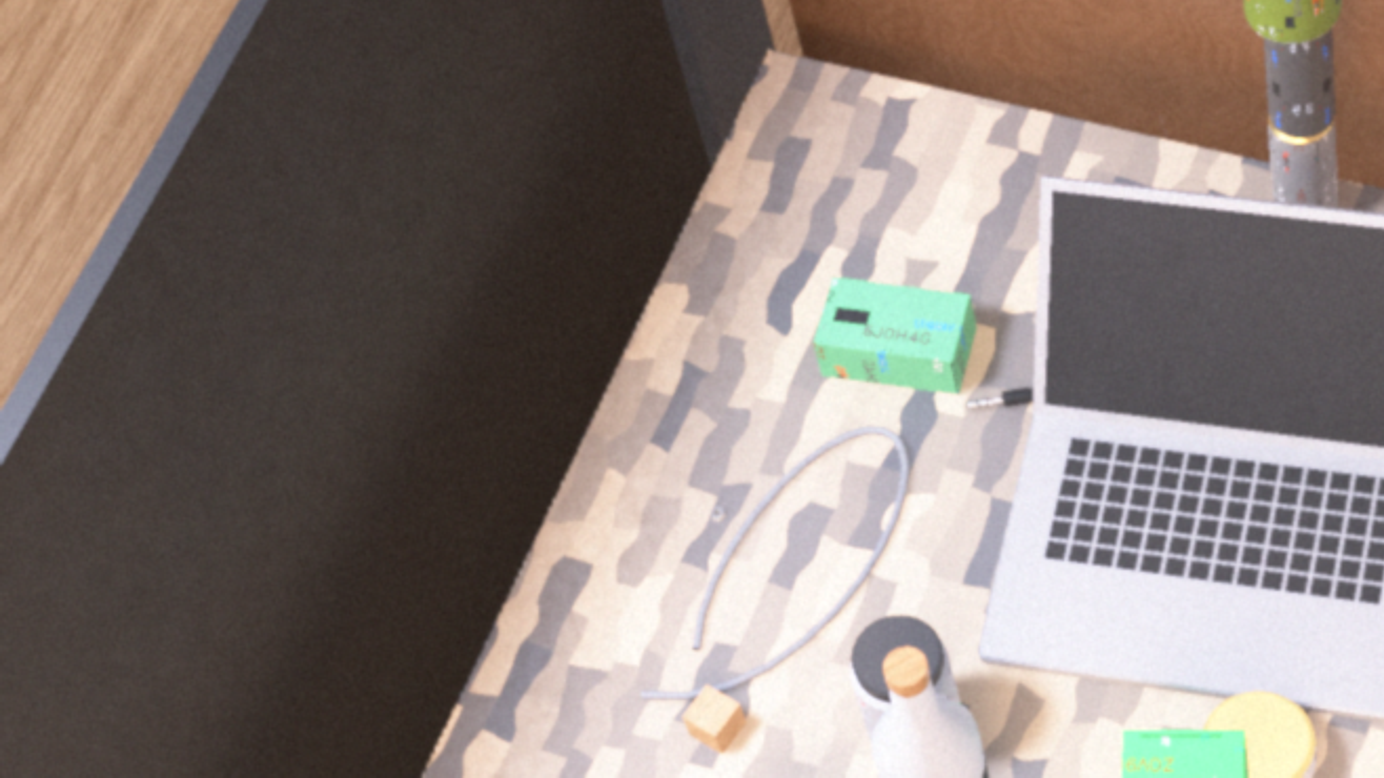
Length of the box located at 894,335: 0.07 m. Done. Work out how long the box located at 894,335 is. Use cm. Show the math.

True size ≈ 7.0 cm, as given
Answer: 7.0 cm
